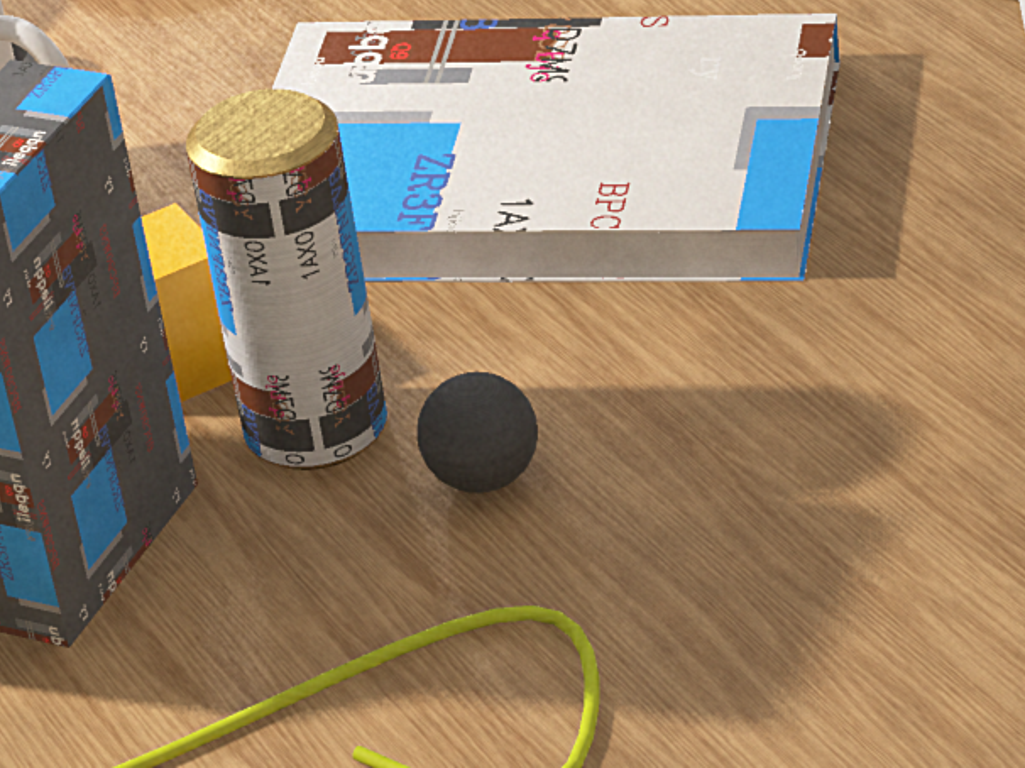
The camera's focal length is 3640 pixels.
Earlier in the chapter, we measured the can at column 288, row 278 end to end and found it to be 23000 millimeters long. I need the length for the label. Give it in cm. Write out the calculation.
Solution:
23000 millimeters can't be right, so I'll go by the picture.
Depth ≈ 128.3 cm
Opposite edges: (253, 92), (327, 466)
Apparent size = √((327 - 253)² + (466 - 92)²) = 381 px
True size = depth × apparent size / focal length = 128.3 × 381 / 3640 = 13.4 cm
